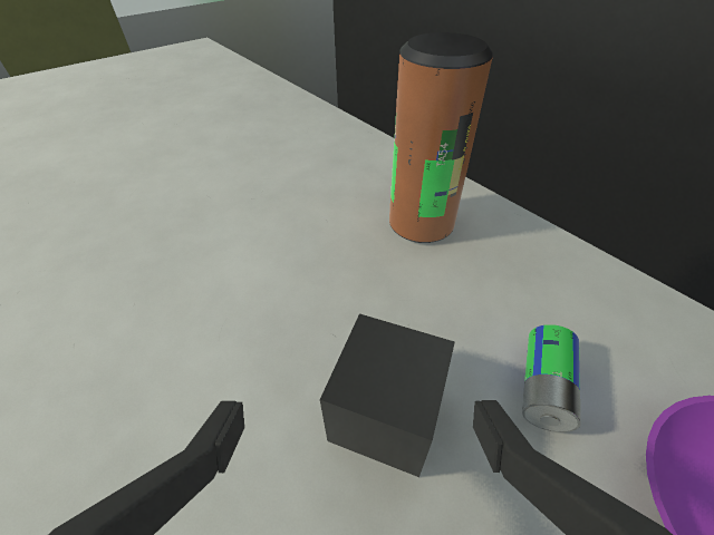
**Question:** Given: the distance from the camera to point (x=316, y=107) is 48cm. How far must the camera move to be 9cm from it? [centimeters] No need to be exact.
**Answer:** 39

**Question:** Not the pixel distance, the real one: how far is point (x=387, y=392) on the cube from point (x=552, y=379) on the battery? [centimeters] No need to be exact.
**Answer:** 9

